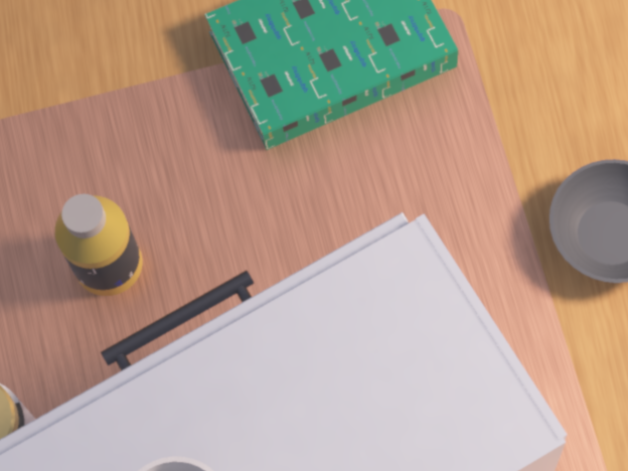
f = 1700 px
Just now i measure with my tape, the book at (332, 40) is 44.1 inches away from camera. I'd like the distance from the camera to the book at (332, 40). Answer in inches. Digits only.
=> 44.1
